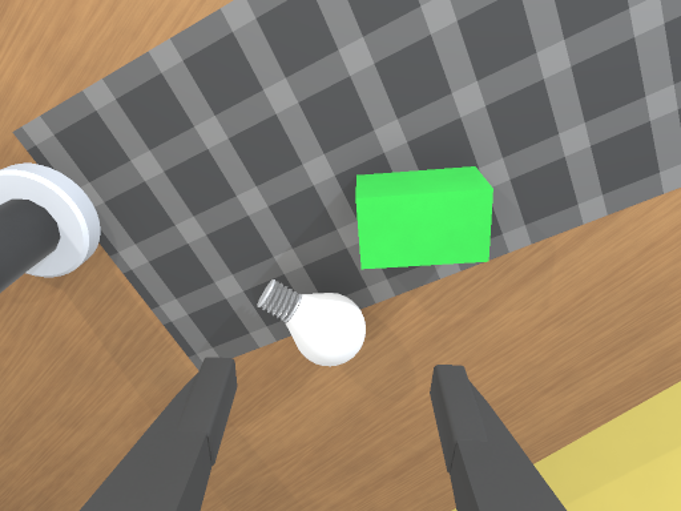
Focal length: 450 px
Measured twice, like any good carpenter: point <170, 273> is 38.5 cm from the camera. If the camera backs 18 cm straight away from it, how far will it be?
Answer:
Going by the figure you gave, it's 56.5 cm.
